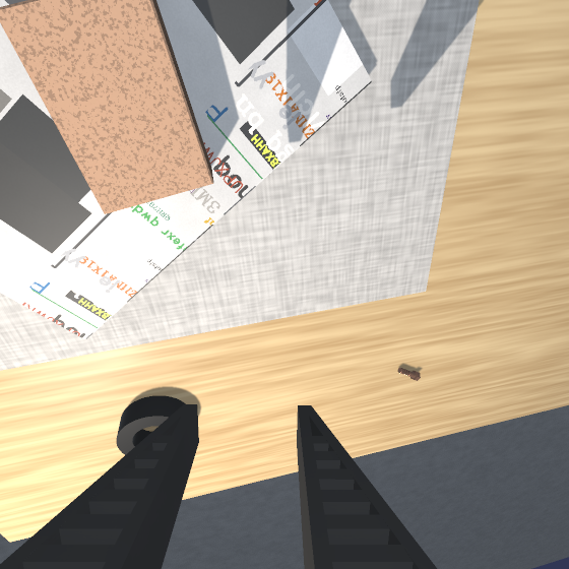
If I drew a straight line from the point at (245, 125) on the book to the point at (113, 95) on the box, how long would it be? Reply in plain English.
The distance is about 0.062 meters.
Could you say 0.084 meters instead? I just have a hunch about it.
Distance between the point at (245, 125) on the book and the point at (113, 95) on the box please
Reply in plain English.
0.062 meters or so.
